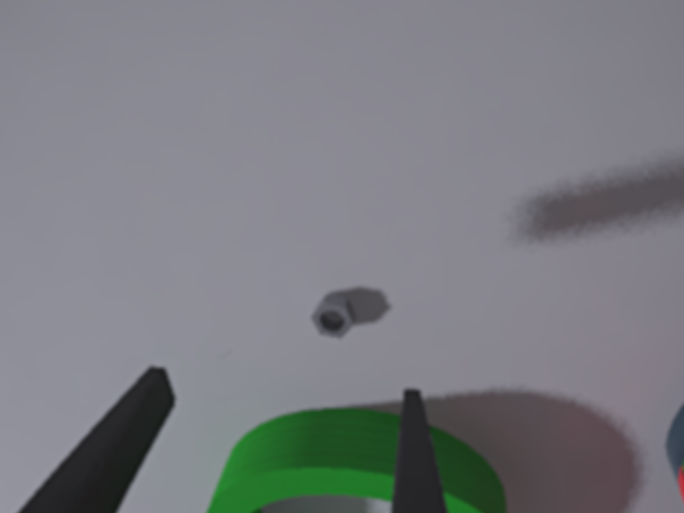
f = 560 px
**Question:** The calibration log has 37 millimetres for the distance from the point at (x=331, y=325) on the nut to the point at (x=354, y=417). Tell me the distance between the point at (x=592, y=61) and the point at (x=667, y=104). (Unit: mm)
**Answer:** about 25 millimetres

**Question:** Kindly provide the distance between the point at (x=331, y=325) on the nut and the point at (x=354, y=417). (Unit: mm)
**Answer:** 37 millimetres

